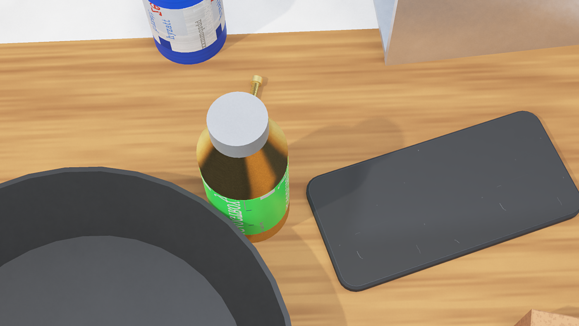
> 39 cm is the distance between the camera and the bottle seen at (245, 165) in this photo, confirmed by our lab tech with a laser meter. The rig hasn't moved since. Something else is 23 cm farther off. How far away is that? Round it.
62 cm
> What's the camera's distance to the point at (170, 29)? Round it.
49 cm
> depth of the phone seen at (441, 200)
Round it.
47 cm
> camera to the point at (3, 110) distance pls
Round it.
51 cm
